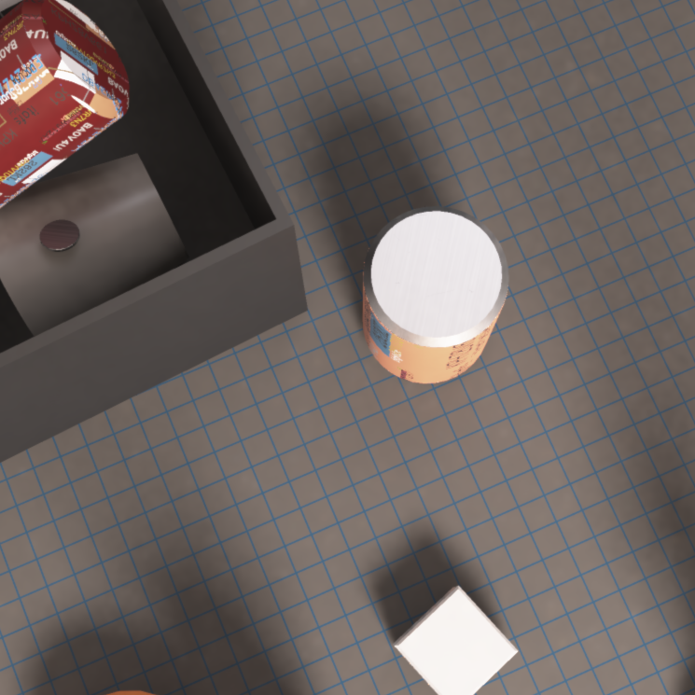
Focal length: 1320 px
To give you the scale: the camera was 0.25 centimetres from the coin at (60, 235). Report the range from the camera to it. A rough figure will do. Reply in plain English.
I think there's been a mix-up: it looks like 69 centimetres, not 0.25 centimetres.
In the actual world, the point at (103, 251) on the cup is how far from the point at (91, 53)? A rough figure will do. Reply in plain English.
About 11 centimetres apart.
